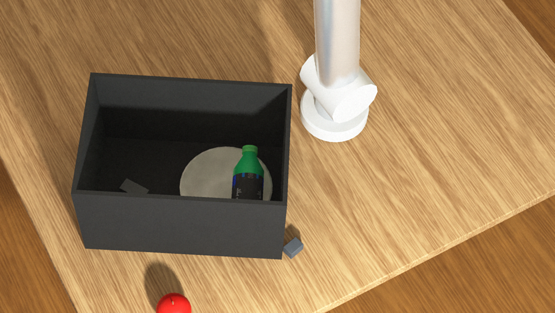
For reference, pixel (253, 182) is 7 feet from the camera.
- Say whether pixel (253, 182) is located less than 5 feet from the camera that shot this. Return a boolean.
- false
